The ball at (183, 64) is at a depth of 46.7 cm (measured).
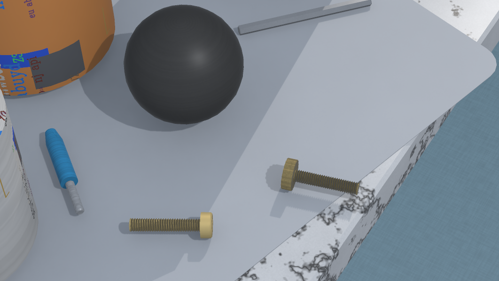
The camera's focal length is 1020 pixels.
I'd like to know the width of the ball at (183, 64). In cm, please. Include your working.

Depth ≈ 46.7 cm (from the question)
Endpoints: (123, 64), (243, 64)
Size in pixels = 243 − 123 = 120 px
Physical size = depth × size in pixels / focal length = 46.7 × 120 / 1020 = 5.5 cm
